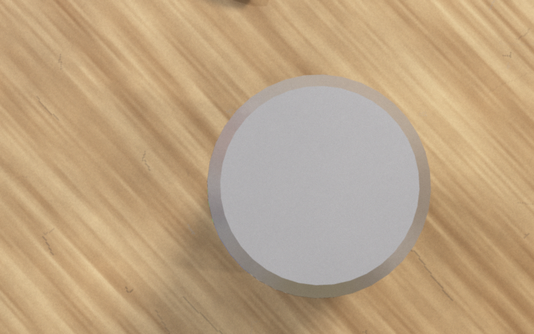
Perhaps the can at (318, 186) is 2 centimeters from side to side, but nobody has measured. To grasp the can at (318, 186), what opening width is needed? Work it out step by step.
Depth ~ 29.5 cm
Edges: (219, 136), (418, 236)
Size in pixels = sqrt((418 - 219)**2 + (236 - 136)**2) = 223 px
Focal length ~ 1000 px
Physical size = depth * size in pixels / focal length = 29.5 * 223 / 1000 = 6.6 cm
